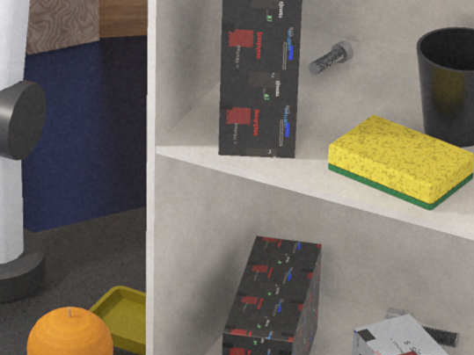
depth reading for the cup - 1.9 metres
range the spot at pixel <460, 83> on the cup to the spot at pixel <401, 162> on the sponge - 0.1 metres
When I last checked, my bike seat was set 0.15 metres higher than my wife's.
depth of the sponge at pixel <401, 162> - 1.9 metres
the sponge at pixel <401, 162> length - 0.1 metres
